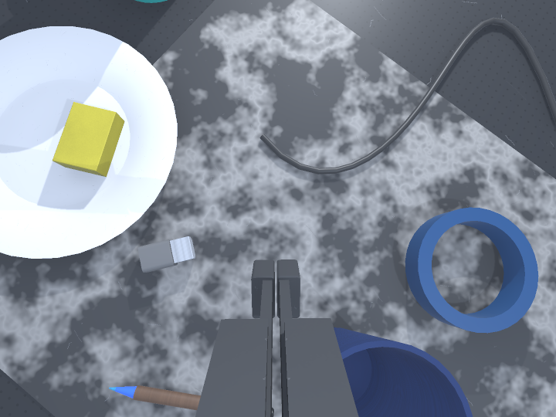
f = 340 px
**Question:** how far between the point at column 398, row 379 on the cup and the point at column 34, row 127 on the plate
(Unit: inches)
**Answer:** It's about 13.7 inches.

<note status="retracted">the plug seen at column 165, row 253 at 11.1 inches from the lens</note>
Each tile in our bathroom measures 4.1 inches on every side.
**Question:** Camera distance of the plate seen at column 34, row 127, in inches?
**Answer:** Approximately 11.4 inches.

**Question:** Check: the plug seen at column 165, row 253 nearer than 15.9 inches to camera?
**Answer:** yes

